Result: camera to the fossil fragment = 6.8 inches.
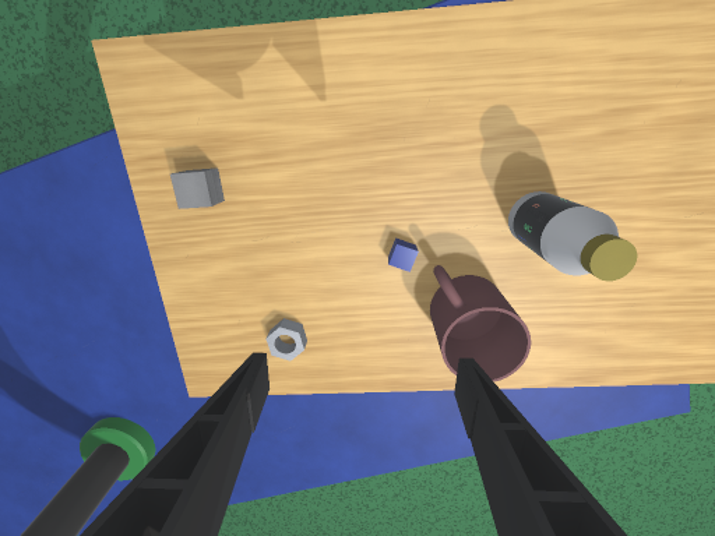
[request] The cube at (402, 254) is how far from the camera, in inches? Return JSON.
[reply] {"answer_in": 14.4}
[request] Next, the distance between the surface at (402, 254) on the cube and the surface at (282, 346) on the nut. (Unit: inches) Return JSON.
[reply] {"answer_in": 7}
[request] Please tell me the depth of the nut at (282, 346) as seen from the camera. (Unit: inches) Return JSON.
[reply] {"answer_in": 16.7}
